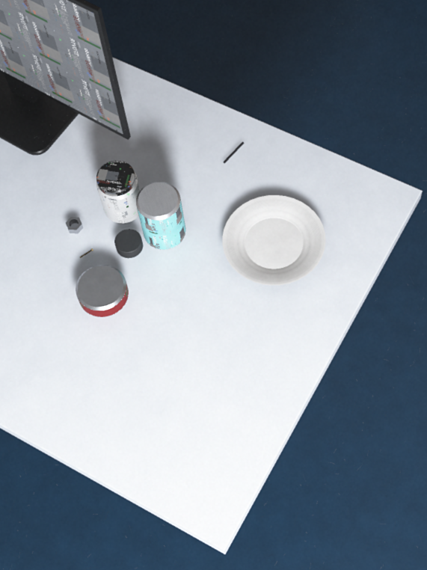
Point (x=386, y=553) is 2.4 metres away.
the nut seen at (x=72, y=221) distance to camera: 1.76 metres
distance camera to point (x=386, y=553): 2.4 metres
